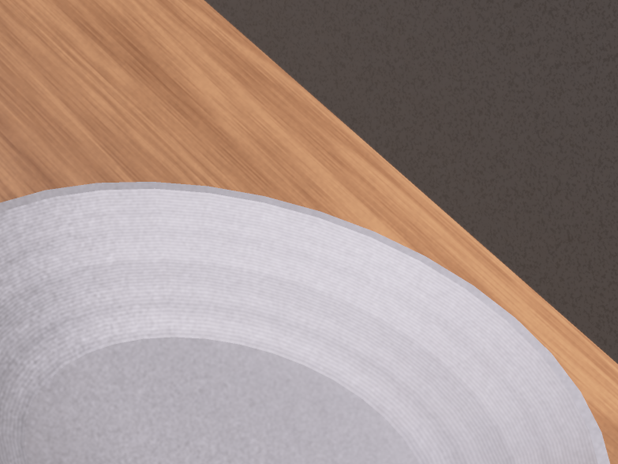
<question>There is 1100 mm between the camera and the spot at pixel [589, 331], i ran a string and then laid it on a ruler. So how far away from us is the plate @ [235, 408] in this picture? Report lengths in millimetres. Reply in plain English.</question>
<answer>That's 595 mm.</answer>
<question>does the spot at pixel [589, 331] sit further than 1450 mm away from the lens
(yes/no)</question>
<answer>no</answer>
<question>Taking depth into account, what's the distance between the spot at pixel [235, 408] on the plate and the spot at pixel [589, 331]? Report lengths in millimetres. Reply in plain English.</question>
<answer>I get 527 mm.</answer>
